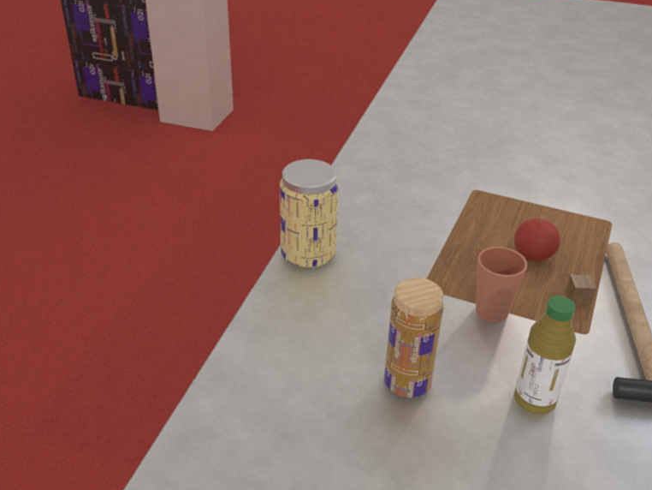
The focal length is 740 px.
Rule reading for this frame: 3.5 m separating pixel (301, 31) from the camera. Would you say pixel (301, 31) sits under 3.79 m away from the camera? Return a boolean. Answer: True
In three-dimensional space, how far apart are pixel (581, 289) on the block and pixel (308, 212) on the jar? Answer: It comes to 0.361 m.
